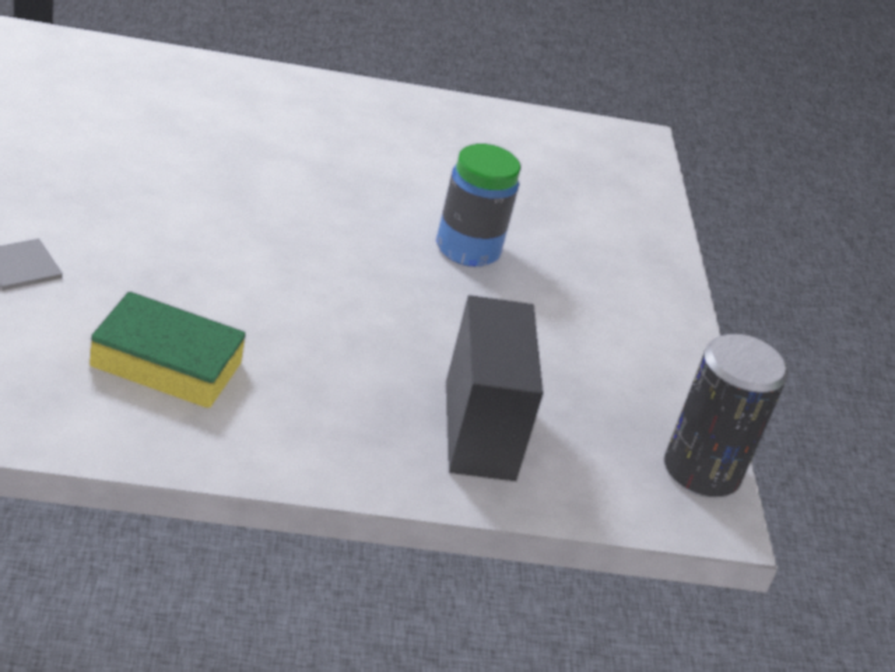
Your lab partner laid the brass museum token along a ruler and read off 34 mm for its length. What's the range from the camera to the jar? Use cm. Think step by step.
Actual size ≈ 11.2 cm
Edge pixels: (463, 265), (494, 144)
Size in the image = √((494 − 463)² + (265 − 144)²) = 125 px
Focal length ≈ 1540 px
Distance from the camera = focal length × actual size ÷ size in the image = 1540 × 11.2 ÷ 125 = 138.0 cm
